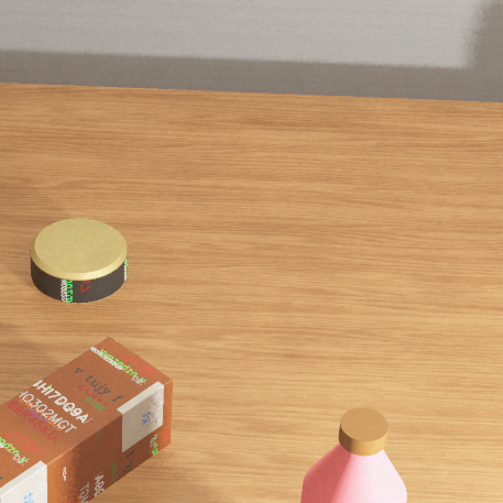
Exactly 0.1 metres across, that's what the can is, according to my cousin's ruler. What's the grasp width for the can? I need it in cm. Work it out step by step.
Real size = 10.0 cm (your figure)
Answer: 10.0 cm
